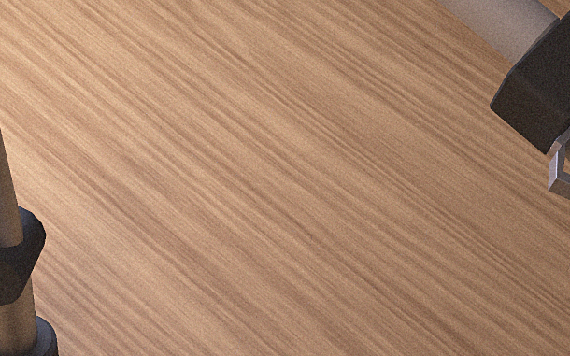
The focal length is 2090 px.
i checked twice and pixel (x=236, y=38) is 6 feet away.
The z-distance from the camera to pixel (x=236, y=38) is 6 feet.
